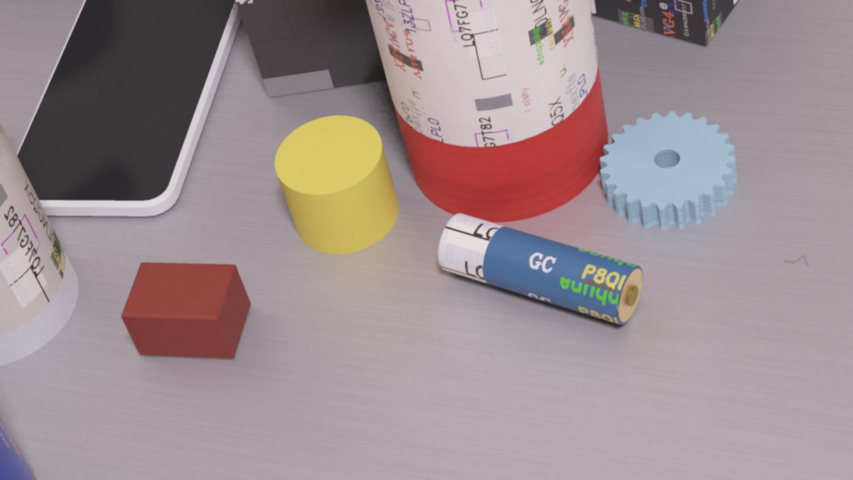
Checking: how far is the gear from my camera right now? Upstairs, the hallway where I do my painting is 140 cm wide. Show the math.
Actual size ≈ 4.8 cm
Edge pixels: (601, 176), (735, 165)
Size in pixels = sqrt((735 - 601)^2 + (176 - 165)^2) = 134 px
Focal length ≈ 1730 px
Depth = focal length * actual size / size in pixels = 1730 * 4.8 / 134 = 62.0 cm
